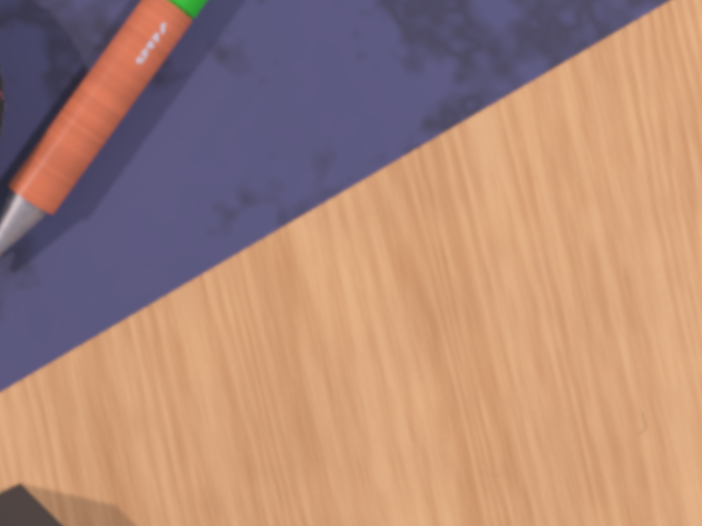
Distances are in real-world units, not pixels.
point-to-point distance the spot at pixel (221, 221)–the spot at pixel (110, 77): 5.1 centimeters.
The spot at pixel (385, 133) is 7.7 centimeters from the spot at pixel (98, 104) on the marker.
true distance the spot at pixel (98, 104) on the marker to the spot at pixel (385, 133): 7.7 centimeters.
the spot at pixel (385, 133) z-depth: 30.2 centimeters.
